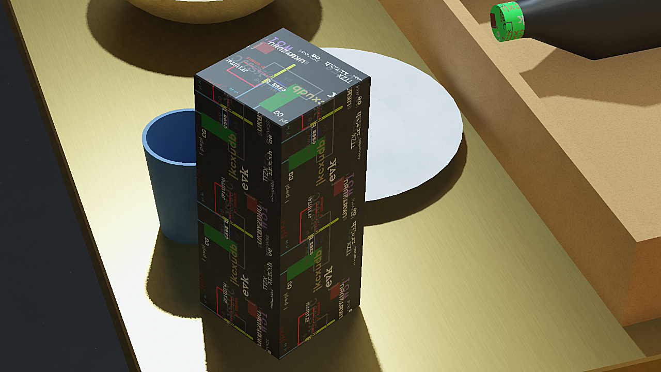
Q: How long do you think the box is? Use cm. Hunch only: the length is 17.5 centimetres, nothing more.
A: 21.4
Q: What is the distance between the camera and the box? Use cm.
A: 105
